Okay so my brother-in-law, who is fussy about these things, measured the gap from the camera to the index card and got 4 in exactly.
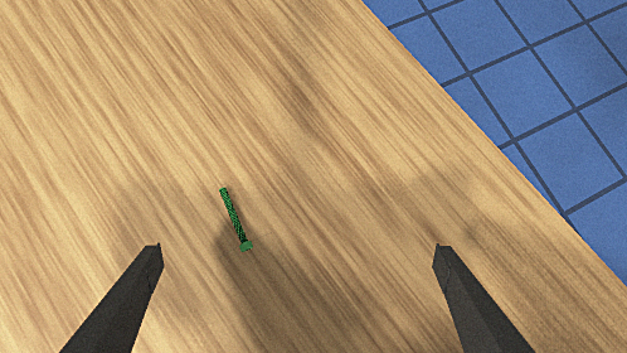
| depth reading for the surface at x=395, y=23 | 10 in |
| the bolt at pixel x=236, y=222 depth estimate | 8 in |
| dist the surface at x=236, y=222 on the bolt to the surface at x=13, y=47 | 6 in |
